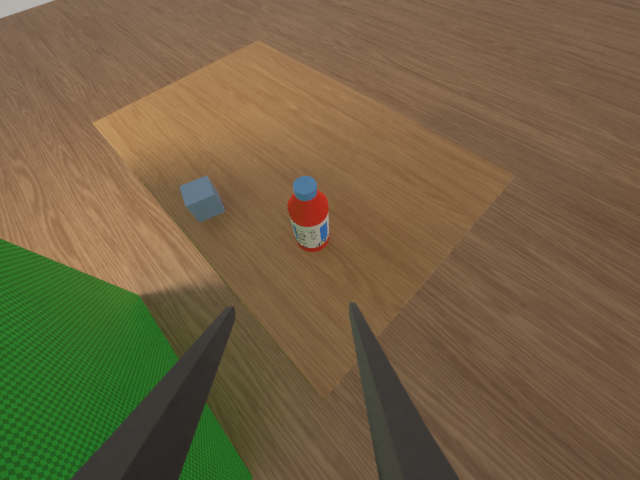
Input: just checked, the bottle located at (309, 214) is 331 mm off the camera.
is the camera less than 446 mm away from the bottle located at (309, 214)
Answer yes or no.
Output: yes
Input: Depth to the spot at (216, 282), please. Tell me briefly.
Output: 1097 mm.
